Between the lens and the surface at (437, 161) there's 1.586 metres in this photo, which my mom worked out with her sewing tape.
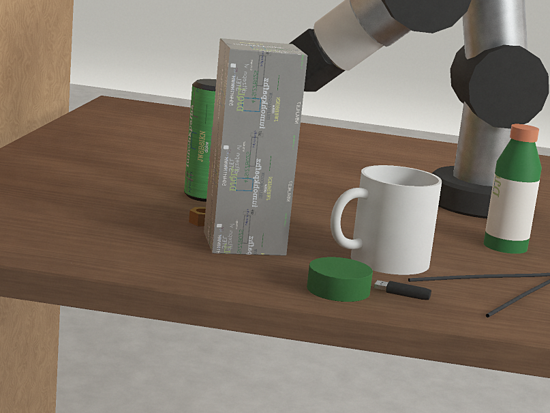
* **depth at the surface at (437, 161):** 1.586 metres
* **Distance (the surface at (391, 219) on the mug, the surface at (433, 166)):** 0.501 metres
